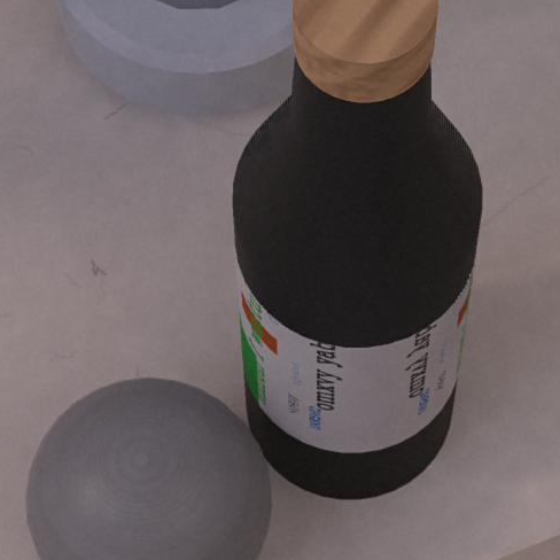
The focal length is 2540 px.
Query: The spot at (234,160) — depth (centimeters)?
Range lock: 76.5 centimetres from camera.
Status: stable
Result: 76.5 centimetres
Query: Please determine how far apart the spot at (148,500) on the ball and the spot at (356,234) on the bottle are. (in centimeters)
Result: 11.4 centimetres
